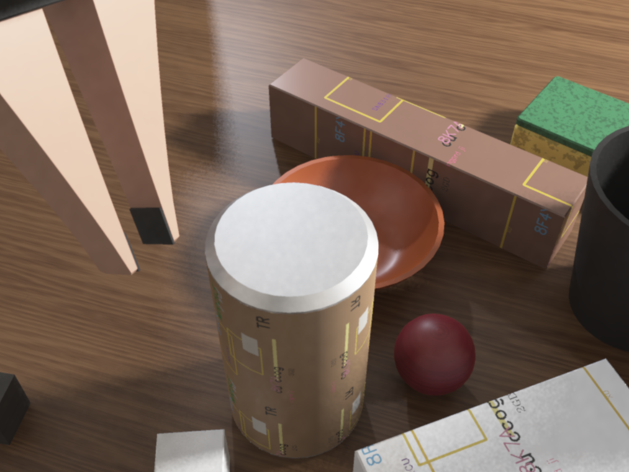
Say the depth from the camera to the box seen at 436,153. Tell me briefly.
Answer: Somewhere near 42.5 cm.
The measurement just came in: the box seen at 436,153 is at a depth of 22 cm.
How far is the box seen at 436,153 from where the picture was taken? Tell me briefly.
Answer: 22 cm, as you mentioned.
